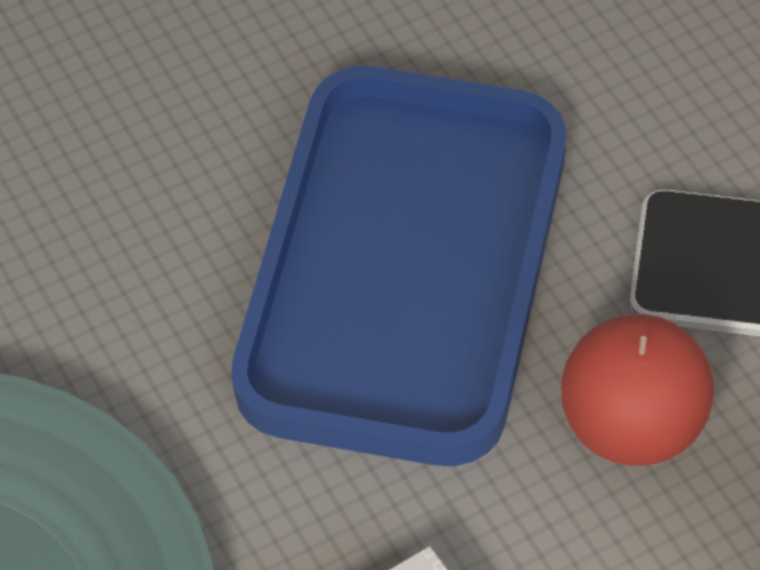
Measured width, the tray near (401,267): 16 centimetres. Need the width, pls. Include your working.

Physical span ≈ 16.0 cm (as stated)
Answer: 16.0 cm
